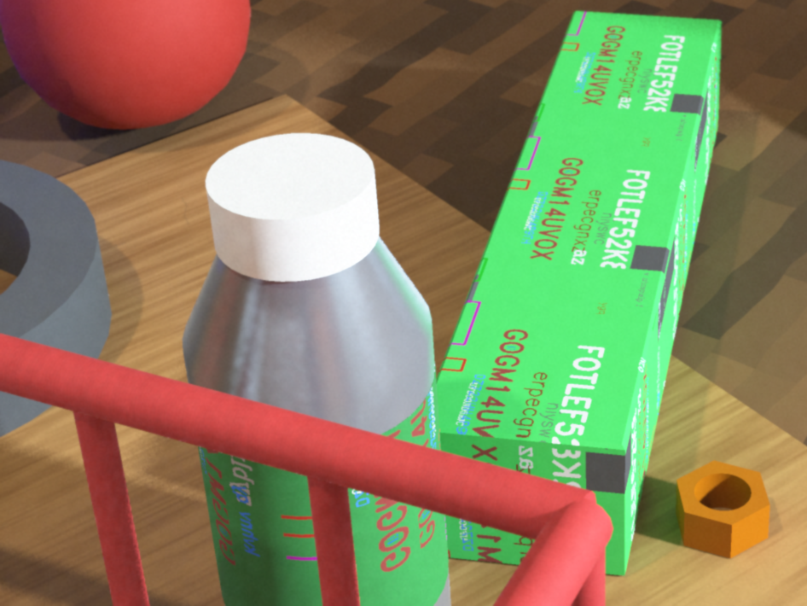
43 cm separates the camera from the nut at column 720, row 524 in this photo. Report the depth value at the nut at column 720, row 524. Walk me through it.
Depth ≈ 43.0 cm (as stated)
So the depth is 43.0 cm.
